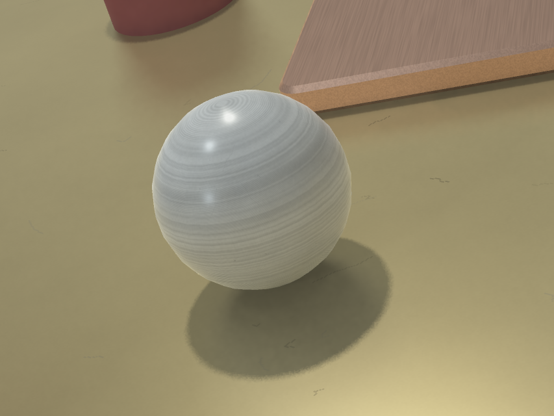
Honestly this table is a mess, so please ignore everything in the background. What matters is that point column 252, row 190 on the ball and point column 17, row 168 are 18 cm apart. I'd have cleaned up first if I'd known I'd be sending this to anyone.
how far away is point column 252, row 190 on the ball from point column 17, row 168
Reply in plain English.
From point column 252, row 190 on the ball to point column 17, row 168 it is 18 cm.
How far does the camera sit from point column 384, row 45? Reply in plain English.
Seen from the camera, point column 384, row 45 lies at a depth of 51 cm.
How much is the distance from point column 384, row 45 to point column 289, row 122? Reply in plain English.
As the crow flies, point column 384, row 45 to point column 289, row 122 is 13 cm.
